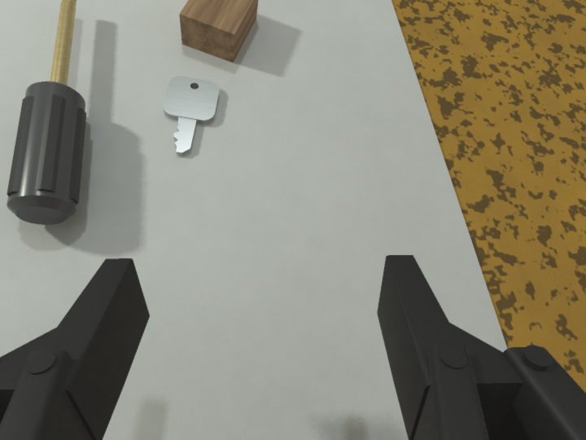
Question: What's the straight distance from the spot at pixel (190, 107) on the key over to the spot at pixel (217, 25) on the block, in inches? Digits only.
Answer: 1.7

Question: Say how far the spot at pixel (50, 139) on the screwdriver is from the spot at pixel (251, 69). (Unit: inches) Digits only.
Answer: 4.1

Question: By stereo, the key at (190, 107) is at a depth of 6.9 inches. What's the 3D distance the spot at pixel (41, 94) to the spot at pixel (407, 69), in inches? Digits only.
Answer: 6.6

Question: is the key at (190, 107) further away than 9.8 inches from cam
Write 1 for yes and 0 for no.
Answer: 0

